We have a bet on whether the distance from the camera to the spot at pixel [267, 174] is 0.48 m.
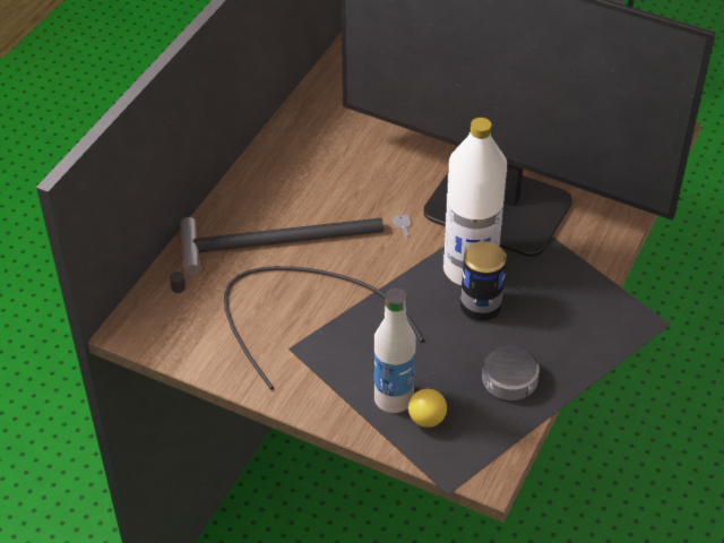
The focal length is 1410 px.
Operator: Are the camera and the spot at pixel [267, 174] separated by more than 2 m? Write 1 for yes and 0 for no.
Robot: 1
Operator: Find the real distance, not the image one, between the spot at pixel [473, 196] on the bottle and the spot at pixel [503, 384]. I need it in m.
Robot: 0.29
